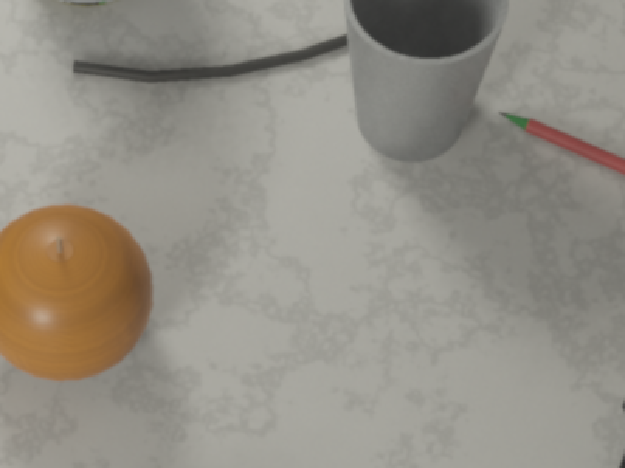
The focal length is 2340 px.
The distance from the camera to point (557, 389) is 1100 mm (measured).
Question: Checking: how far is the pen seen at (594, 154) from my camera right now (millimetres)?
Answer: 1161

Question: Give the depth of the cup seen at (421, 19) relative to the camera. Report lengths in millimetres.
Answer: 1154

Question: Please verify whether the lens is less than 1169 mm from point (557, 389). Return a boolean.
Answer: true

